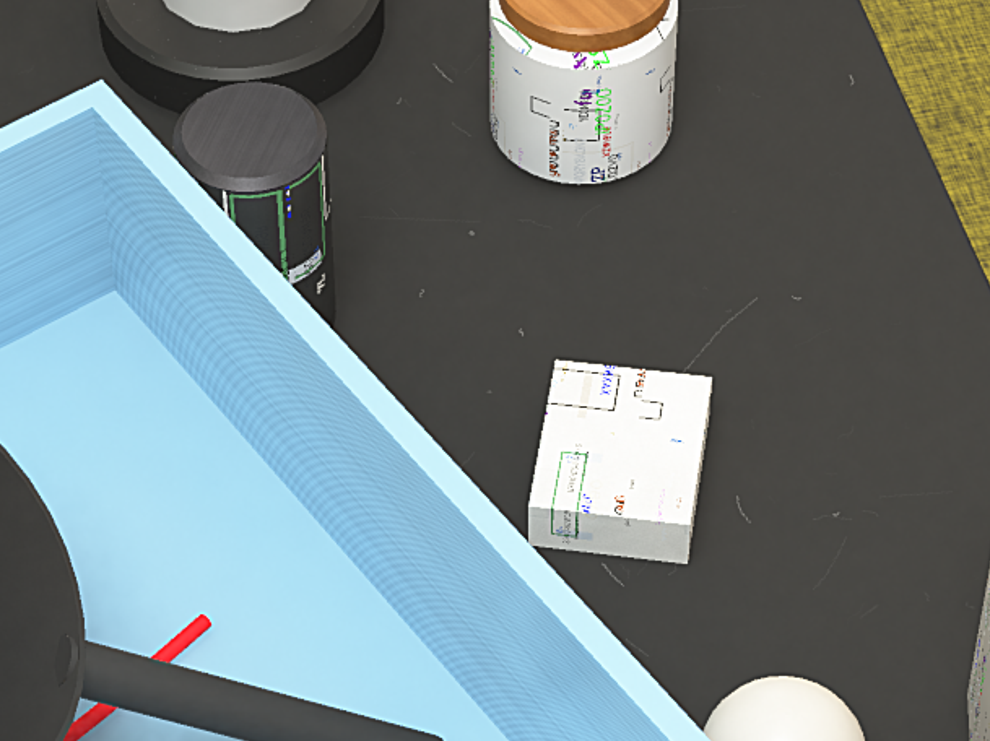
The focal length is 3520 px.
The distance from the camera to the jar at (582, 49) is 157 cm.
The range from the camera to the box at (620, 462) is 150 cm.
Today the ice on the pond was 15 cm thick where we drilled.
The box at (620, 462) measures 7 cm across.
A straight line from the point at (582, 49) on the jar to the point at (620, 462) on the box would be 20 cm long.
